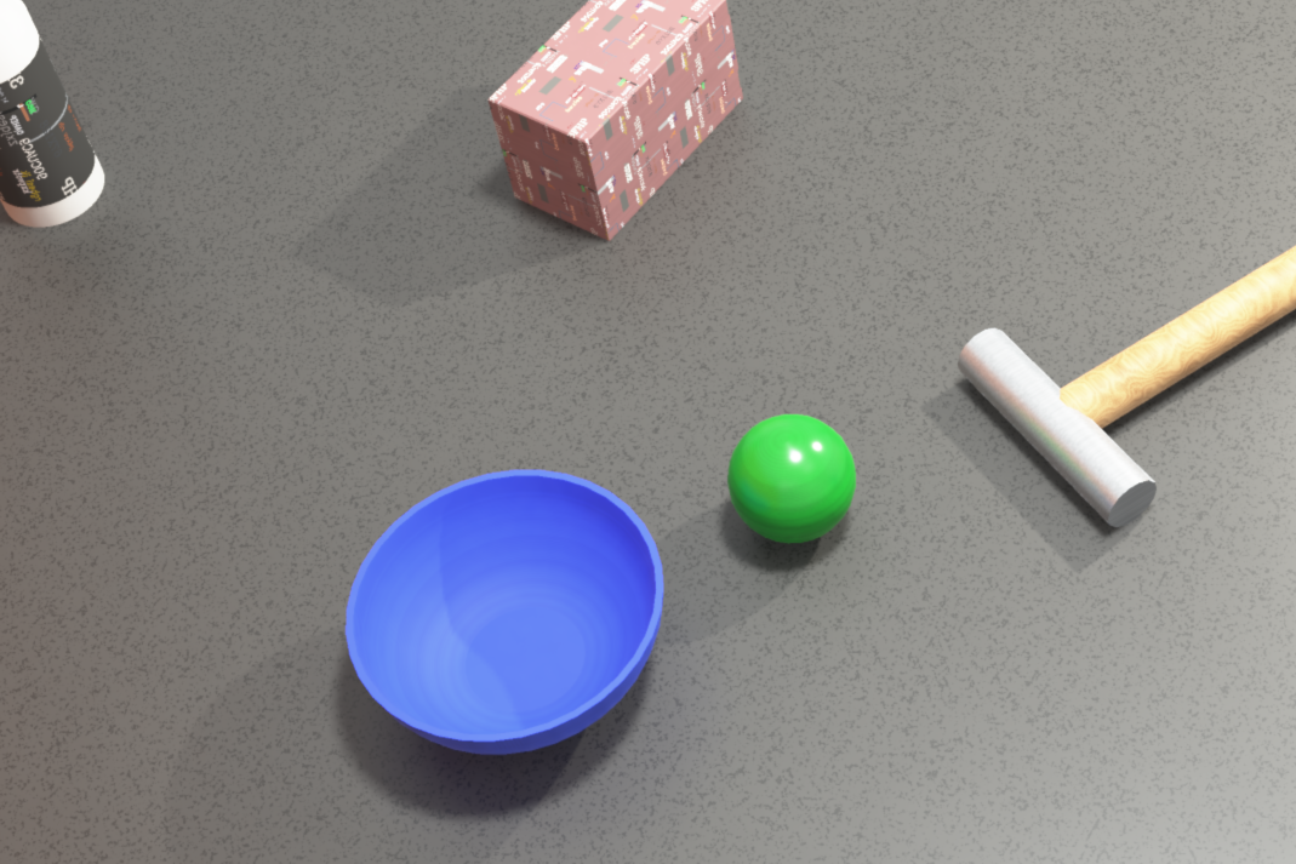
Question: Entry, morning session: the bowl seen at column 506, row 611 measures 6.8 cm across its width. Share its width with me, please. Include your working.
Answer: Physical span ≈ 6.8 cm, as given
Answer: 6.8 cm
